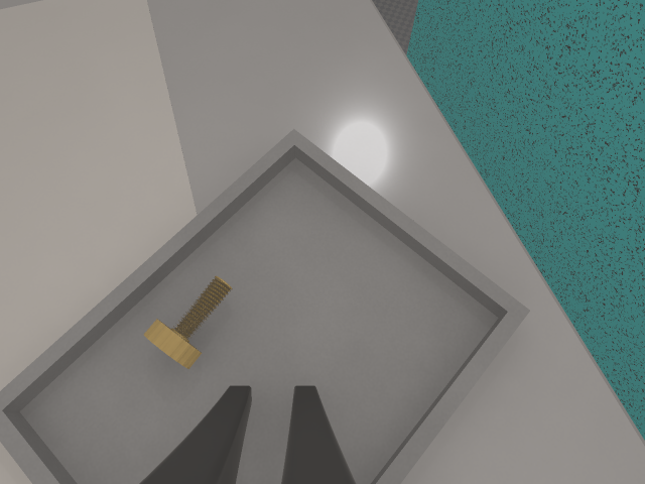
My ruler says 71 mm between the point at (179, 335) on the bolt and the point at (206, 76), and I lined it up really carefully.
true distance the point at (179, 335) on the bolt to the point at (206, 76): 71 mm.
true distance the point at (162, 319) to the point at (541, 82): 315 mm.
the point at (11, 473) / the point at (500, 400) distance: 94 mm.
